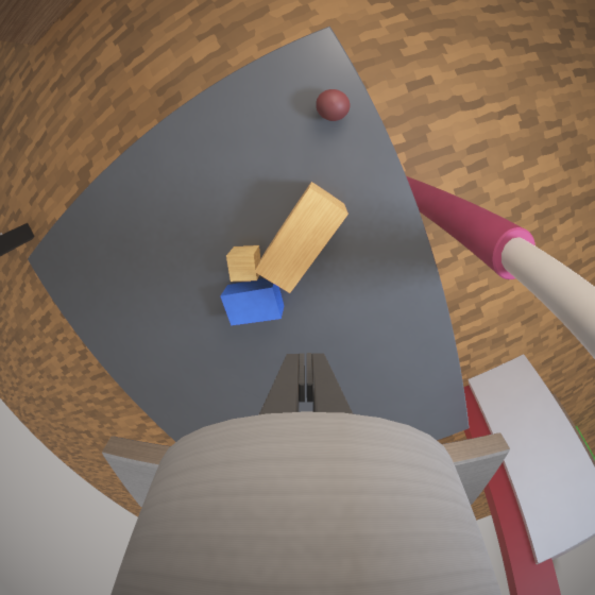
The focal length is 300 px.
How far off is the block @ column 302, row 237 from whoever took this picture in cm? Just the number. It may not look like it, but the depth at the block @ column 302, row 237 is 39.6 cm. 39.6
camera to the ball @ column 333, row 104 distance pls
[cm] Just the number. 33.3
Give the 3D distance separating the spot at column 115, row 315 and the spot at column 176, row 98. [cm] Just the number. 104.6
